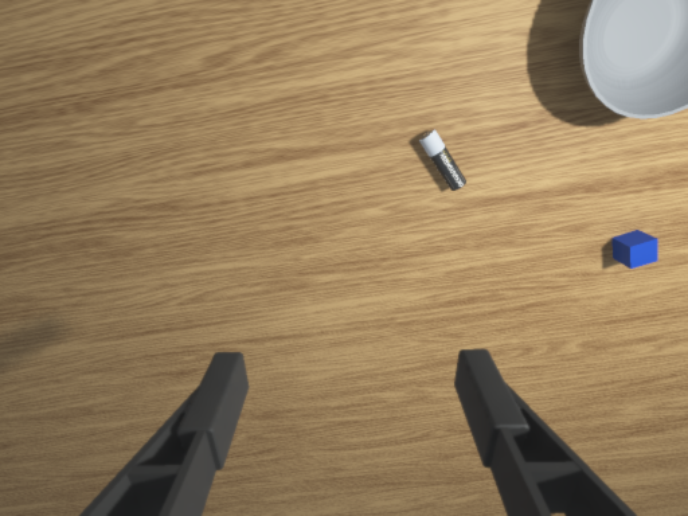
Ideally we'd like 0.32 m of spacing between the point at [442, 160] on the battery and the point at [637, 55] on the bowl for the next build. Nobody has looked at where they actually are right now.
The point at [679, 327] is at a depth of 0.47 m.
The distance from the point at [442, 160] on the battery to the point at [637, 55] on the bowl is 0.2 m.
